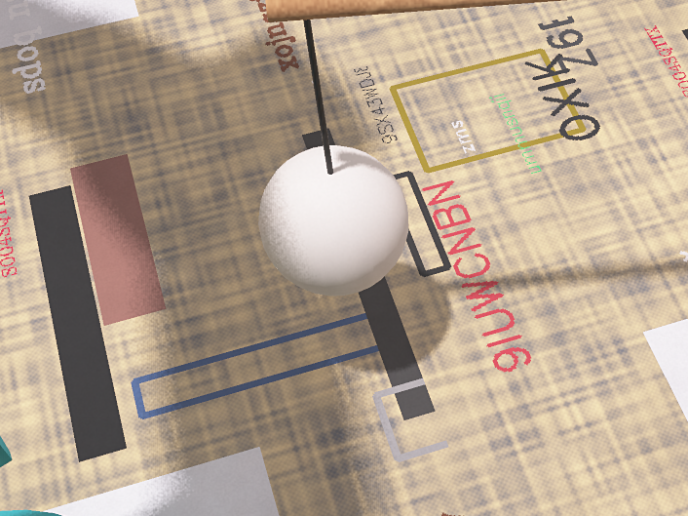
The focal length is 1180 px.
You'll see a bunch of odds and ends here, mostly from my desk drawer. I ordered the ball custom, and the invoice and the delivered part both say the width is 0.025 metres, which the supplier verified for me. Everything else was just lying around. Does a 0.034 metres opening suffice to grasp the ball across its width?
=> Yes
